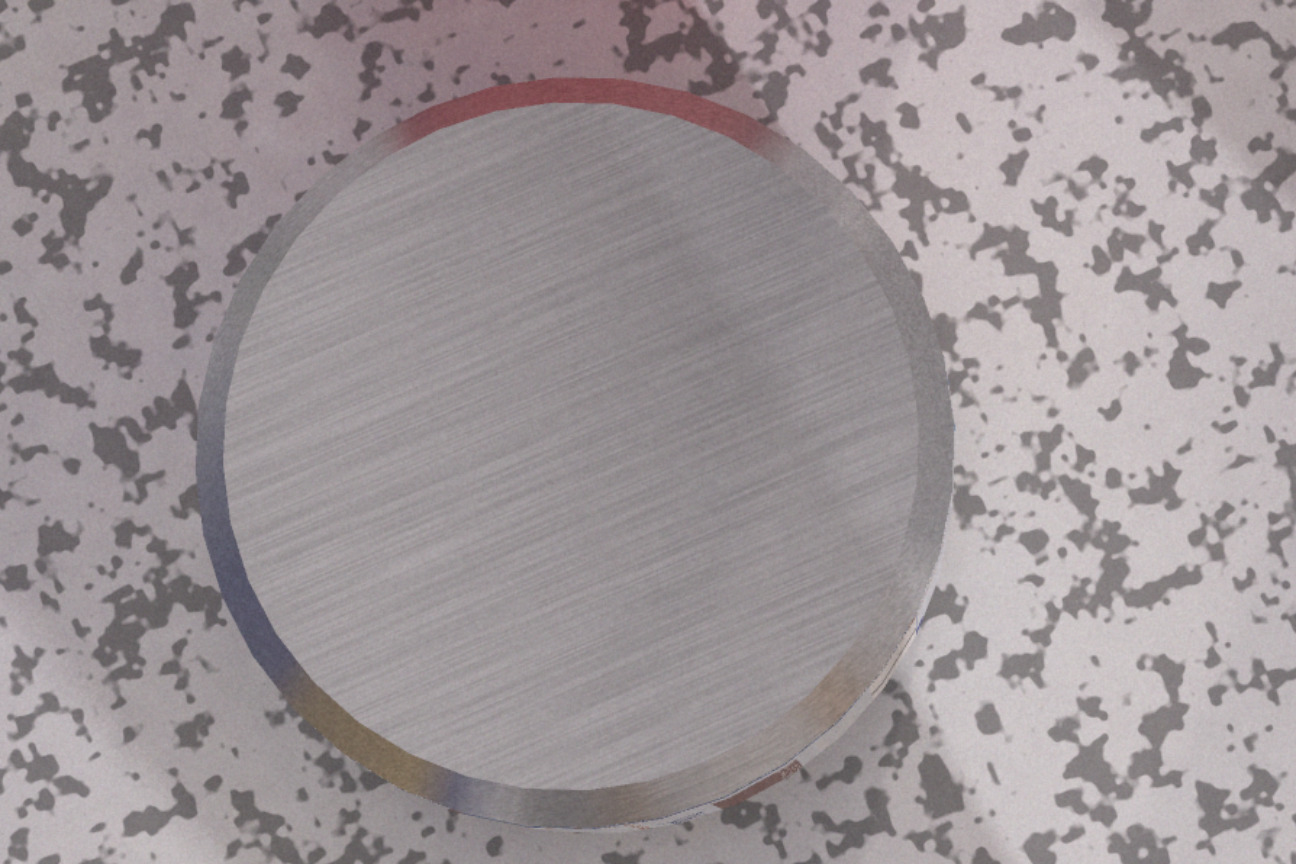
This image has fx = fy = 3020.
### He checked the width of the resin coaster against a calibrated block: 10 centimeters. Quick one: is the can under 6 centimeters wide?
No

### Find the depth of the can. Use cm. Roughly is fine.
Roughly 33 centimeters

